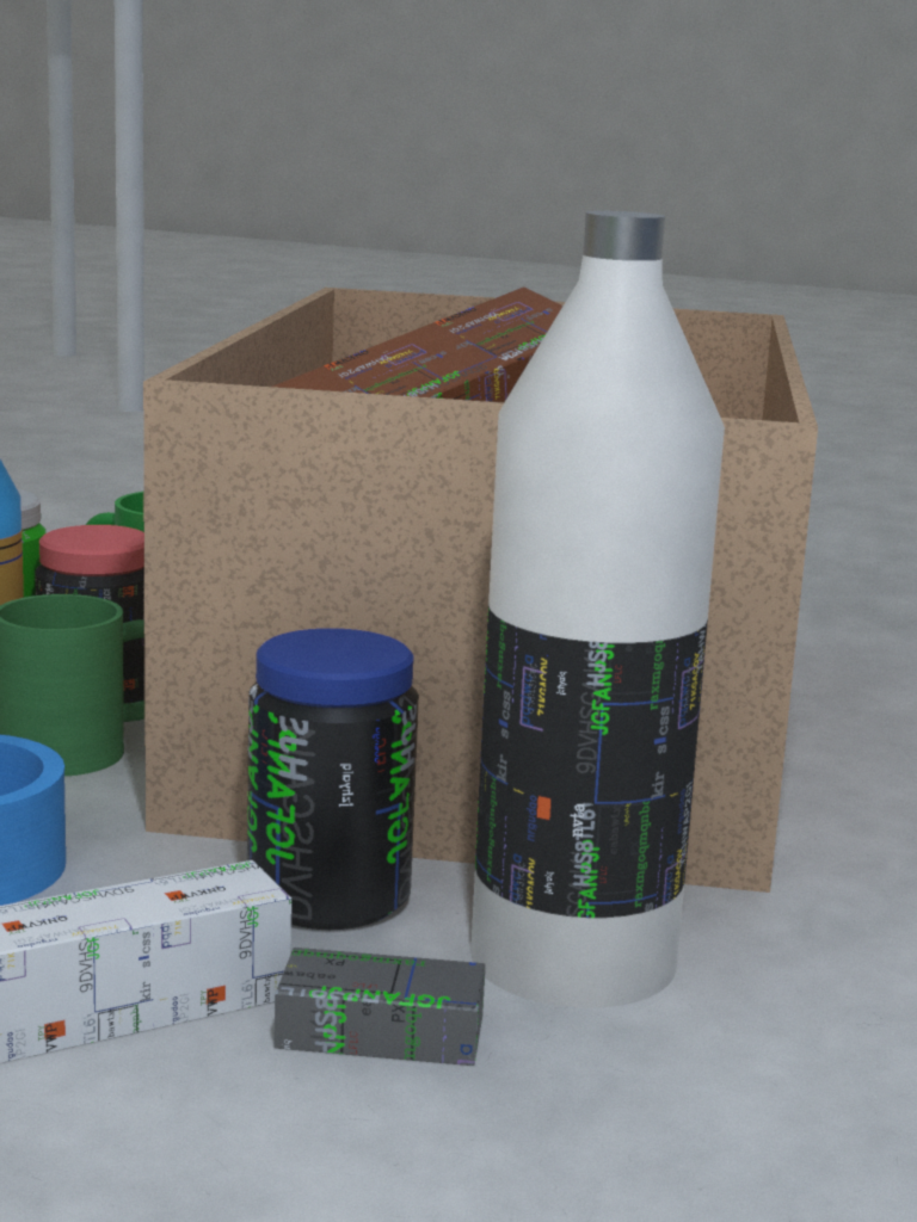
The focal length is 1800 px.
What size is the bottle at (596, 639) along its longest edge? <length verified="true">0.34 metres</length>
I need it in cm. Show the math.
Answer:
Physical span = 34.0 cm (given)
There's nothing to calculate: the length is 34.0 cm.
